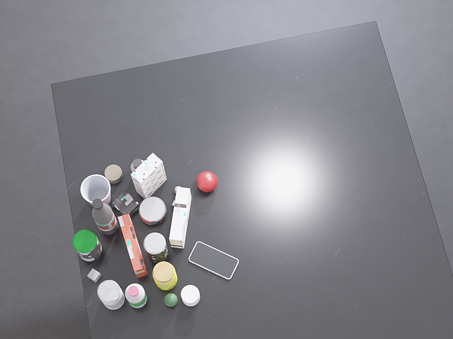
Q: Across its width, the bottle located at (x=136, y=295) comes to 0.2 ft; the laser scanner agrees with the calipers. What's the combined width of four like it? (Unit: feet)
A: 0.8 ft.
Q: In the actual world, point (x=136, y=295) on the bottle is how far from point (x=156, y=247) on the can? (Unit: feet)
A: ~0.6 ft.
